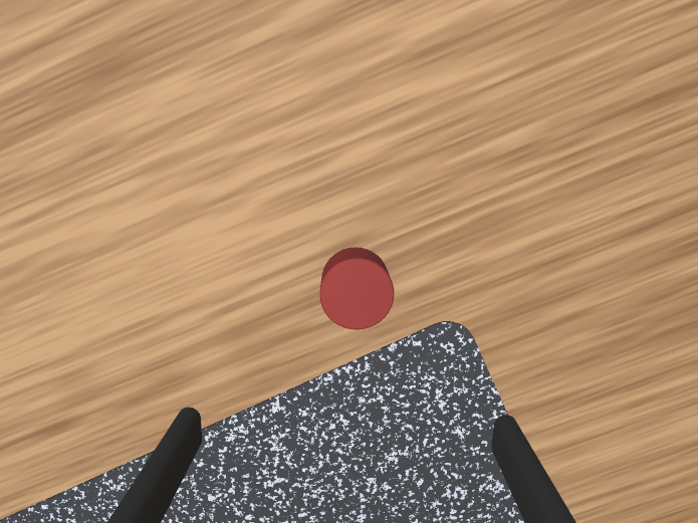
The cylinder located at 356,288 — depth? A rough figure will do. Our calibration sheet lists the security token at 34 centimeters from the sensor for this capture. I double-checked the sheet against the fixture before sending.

18 centimeters

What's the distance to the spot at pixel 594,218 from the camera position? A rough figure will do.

20 centimeters

